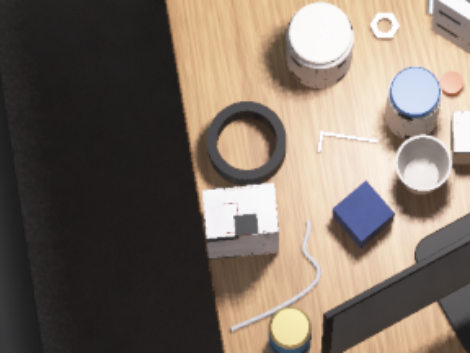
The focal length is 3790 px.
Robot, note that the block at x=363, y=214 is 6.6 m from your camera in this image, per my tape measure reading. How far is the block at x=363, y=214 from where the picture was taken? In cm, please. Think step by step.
Distance = 660.0 cm (from the question)
So the depth is 660.0 cm.
